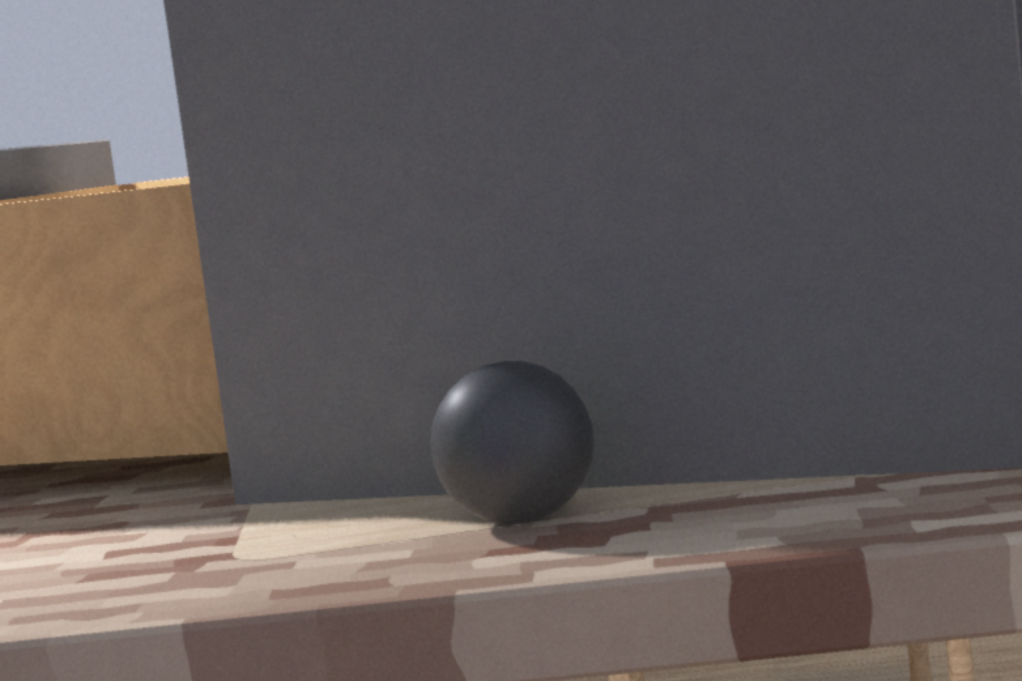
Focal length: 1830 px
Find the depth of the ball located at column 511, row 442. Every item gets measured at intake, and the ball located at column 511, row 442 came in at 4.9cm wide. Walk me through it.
Actual span ≈ 4.9 cm (your figure)
Edge pixels: (455, 499), (569, 385)
Span in the image = √((569 − 455)² + (499 − 385)²) = 161 px
Distance from the camera = focal length × actual span ÷ span in the image = 1830 × 4.9 ÷ 161 = 55.7 cm
